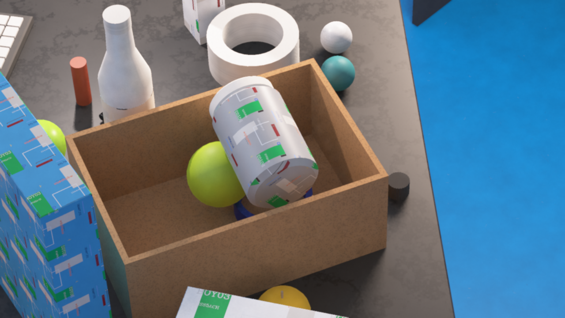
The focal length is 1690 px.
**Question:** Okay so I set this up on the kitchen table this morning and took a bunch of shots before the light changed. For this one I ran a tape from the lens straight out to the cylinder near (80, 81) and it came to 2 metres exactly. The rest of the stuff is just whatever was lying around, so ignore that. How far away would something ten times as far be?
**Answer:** 20 metres

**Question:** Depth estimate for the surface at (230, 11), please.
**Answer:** about 2.07 metres

